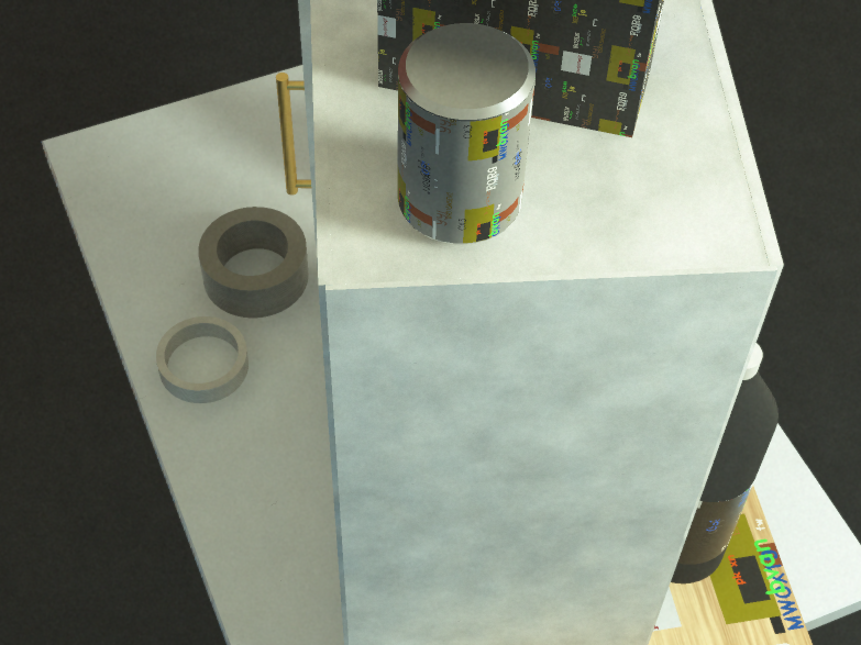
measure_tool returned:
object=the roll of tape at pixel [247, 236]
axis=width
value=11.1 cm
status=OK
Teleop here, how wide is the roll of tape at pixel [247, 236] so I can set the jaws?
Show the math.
Actual size ~ 11.1 cm (as stated)
Answer: 11.1 cm
